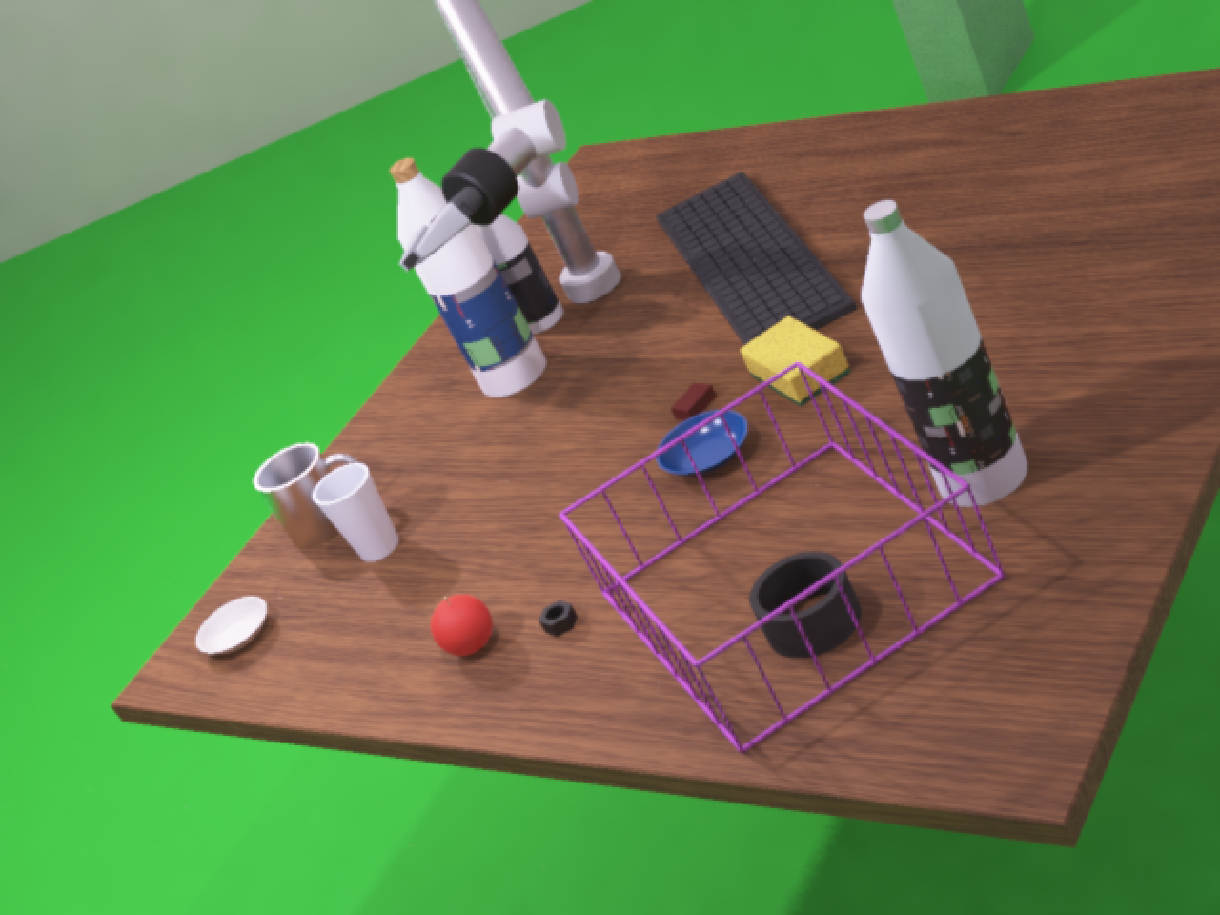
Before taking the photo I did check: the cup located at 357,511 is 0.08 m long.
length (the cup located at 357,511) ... 0.08 m
